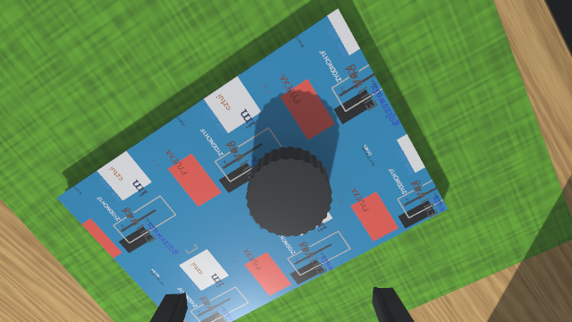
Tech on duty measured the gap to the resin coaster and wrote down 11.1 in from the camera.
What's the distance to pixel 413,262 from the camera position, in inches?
10.4 in
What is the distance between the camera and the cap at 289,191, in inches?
8.3 in
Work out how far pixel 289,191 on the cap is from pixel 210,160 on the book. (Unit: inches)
2.2 in
